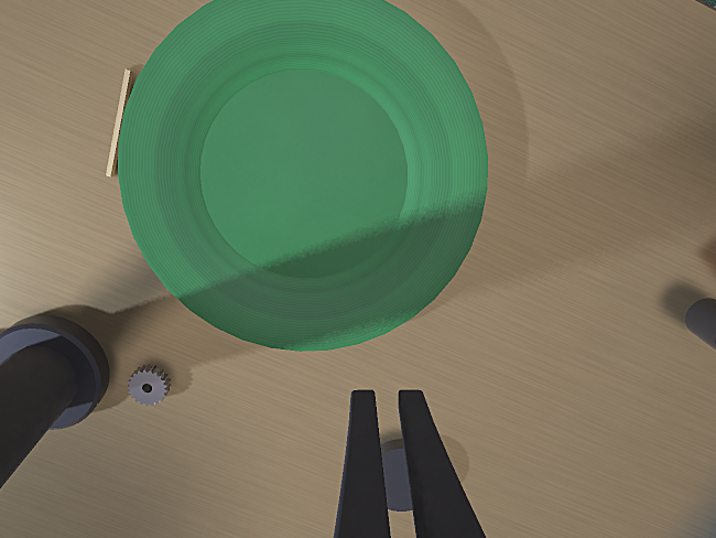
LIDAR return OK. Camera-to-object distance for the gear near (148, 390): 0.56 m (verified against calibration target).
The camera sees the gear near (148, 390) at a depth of 0.56 m.
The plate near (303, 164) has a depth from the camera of 0.51 m.
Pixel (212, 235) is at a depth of 0.52 m.
